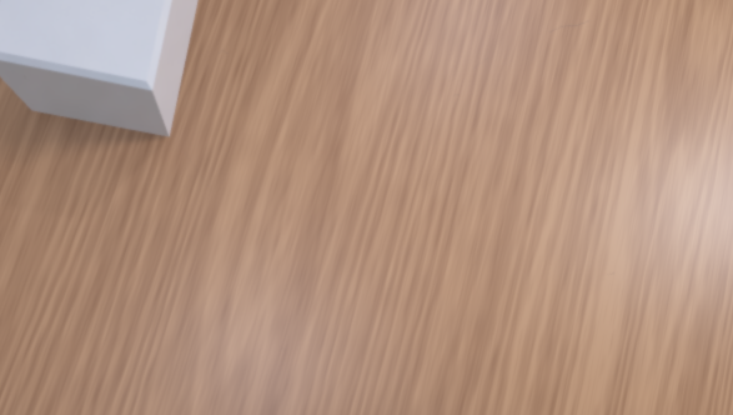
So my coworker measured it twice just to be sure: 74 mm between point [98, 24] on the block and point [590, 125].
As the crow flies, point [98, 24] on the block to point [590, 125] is 74 mm.
